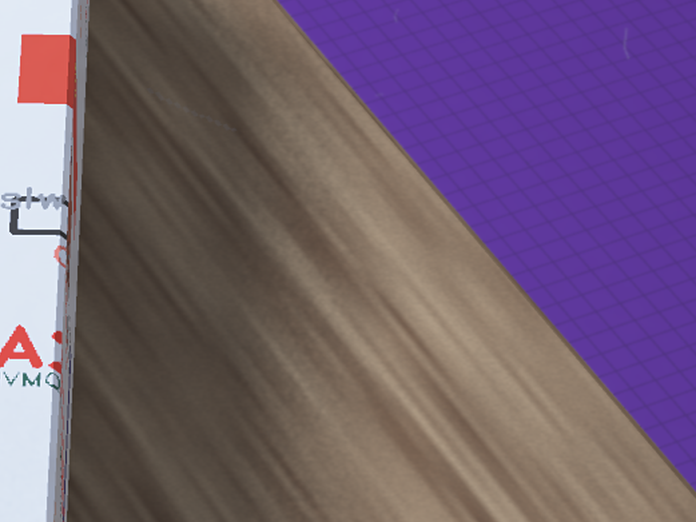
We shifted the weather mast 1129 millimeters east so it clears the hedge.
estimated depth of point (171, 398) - 513 millimeters
